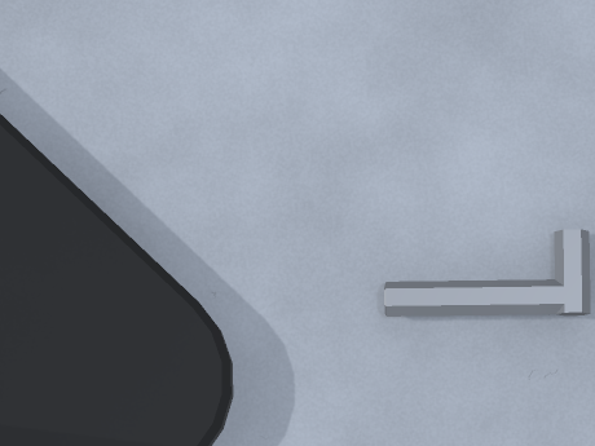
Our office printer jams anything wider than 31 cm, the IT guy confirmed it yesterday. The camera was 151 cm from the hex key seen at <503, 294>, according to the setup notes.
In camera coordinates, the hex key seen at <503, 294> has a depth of 151 cm.
